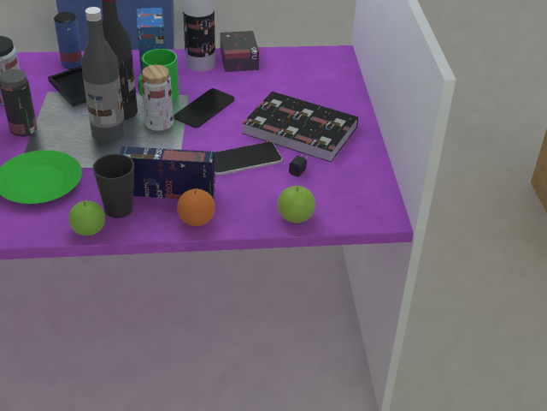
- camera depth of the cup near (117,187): 1.6 m
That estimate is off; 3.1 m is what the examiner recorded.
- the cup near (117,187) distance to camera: 3.1 m
